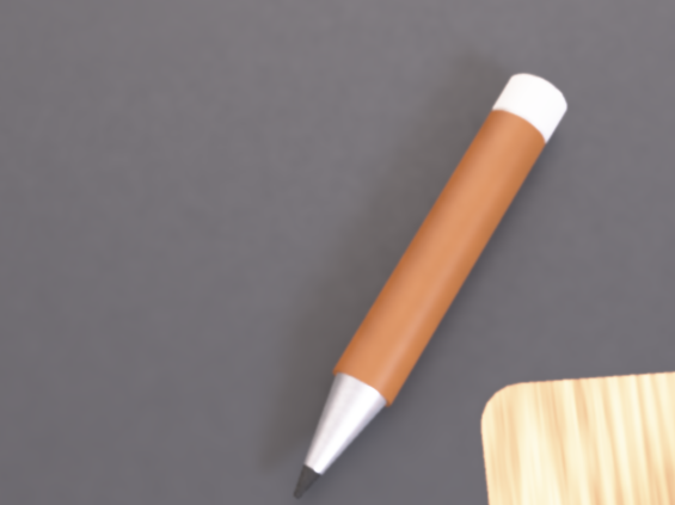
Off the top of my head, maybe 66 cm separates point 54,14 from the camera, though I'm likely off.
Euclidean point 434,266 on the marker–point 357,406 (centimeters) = 4
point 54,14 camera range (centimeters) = 40
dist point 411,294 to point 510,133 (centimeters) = 5
